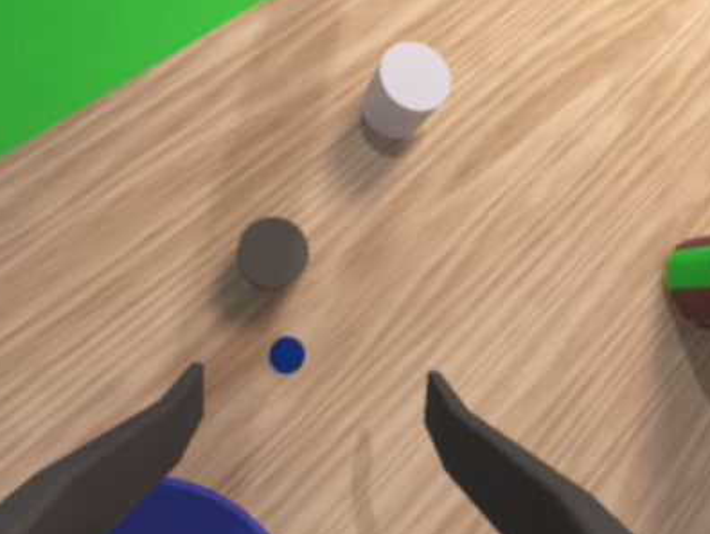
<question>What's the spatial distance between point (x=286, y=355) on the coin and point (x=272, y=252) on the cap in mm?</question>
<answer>60</answer>
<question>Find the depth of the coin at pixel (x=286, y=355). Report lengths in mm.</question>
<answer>229</answer>
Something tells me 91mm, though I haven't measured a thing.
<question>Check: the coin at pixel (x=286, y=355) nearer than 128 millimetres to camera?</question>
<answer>No</answer>
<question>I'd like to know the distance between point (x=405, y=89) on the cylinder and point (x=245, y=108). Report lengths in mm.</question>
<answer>99</answer>
